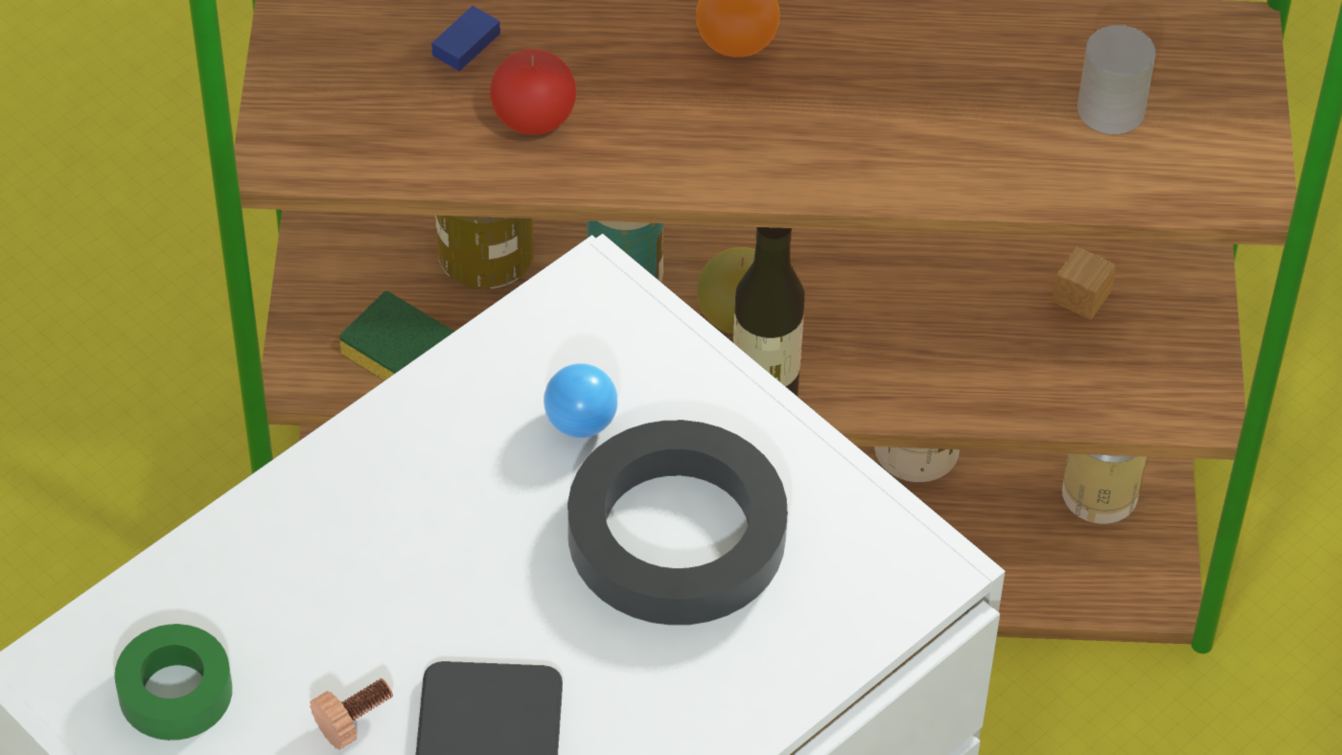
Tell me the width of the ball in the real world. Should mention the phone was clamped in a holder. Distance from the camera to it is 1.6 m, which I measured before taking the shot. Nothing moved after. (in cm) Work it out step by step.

Distance = 160.0 cm (your figure)
Opposite edges: (554, 374), (606, 426)
Size in the image = sqrt((606 - 554)^2 + (426 - 374)^2) = 74 px
Focal length: about 3600 px
Physical size = distance * size in the image / focal length = 160.0 * 74 / 3600 = 3.3 cm
